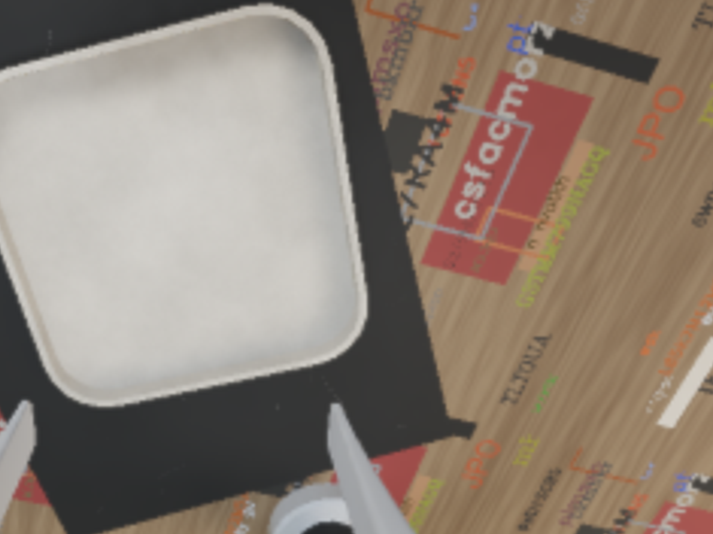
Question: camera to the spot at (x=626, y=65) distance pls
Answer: ~42.7 cm

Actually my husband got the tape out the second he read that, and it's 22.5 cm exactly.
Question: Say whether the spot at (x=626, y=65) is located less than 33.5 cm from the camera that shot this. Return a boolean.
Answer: true

